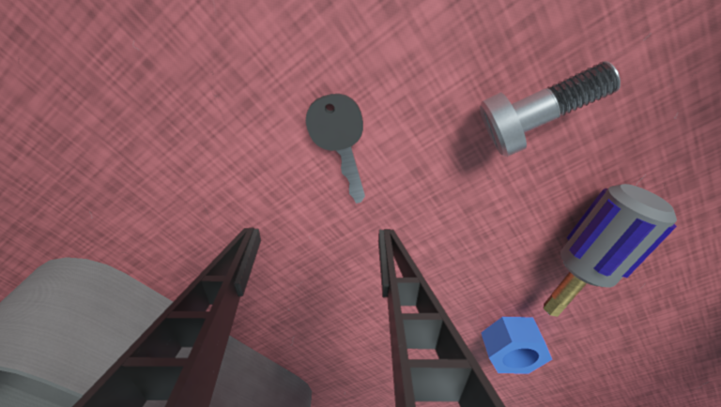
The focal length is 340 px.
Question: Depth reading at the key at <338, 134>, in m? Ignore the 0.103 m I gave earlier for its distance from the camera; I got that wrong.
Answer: 0.139 m.

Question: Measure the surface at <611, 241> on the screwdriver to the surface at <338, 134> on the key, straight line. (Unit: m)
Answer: 0.122 m.

